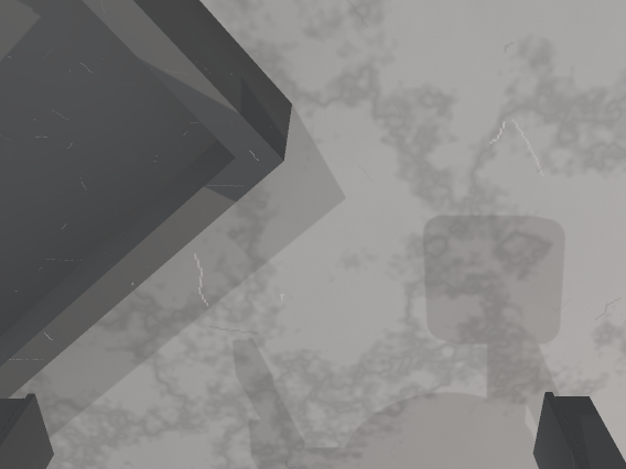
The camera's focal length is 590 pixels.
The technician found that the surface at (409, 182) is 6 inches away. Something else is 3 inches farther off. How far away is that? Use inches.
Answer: 9 inches
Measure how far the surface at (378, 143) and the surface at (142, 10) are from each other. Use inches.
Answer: 3 inches
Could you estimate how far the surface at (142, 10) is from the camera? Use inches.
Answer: 4 inches
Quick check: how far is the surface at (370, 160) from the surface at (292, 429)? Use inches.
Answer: 4 inches
